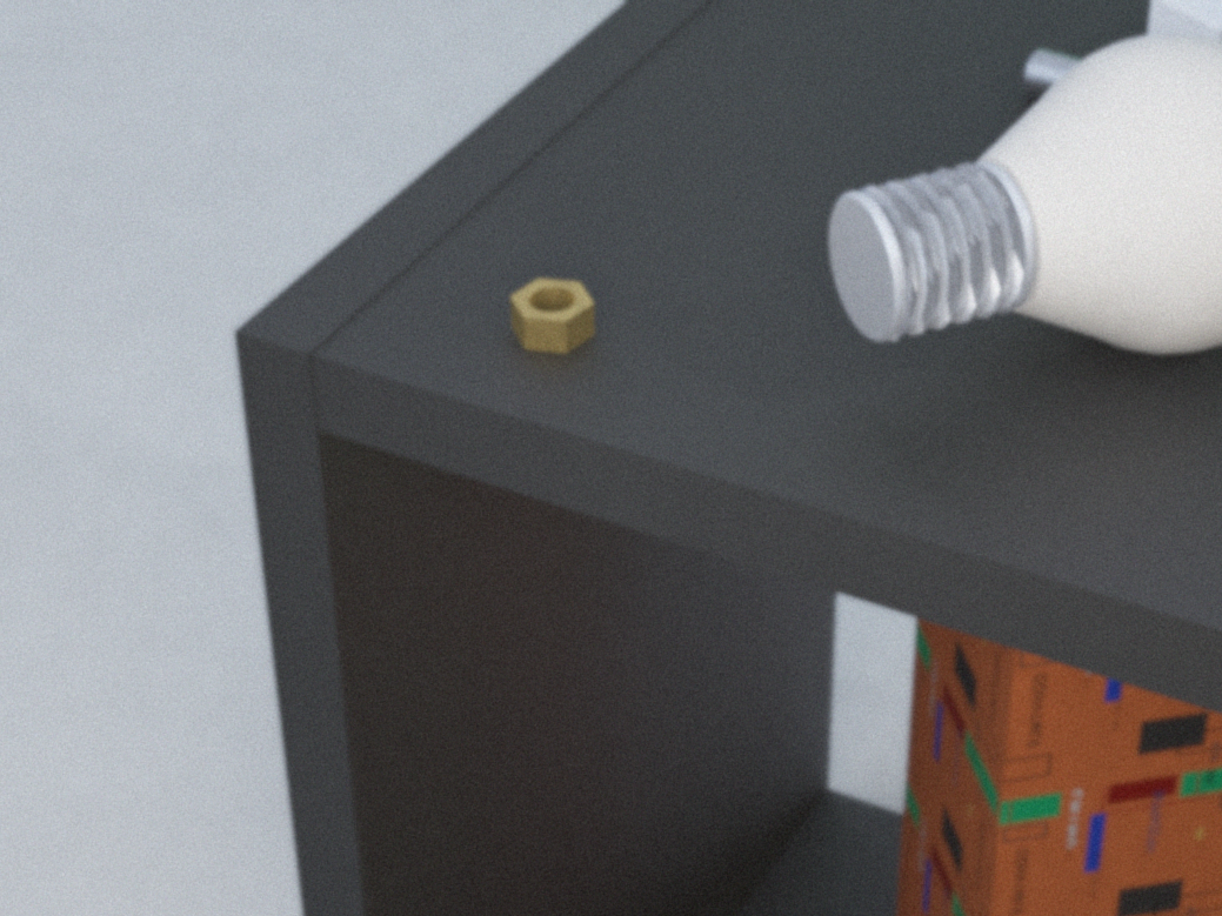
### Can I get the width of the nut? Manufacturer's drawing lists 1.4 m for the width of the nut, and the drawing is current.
Roughly 1.4 cm. The 1.4 m figure must have the wrong number or unit.

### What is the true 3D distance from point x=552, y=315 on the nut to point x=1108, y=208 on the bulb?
approximately 9.7 cm

